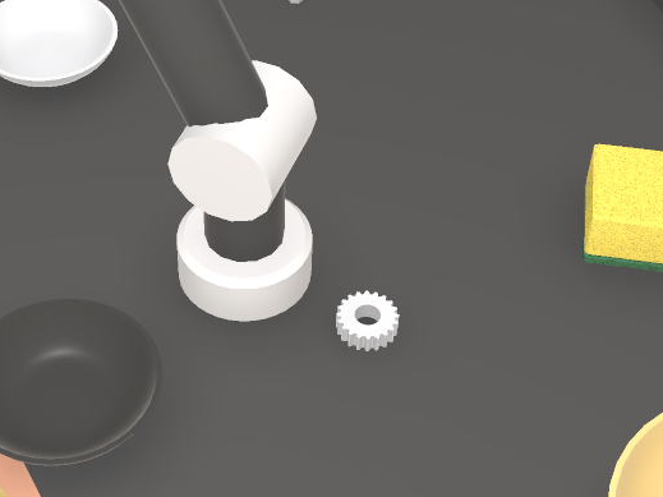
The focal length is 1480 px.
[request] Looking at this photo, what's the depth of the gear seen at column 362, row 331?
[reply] 31.5 in
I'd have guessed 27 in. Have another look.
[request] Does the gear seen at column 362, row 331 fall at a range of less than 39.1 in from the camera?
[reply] yep
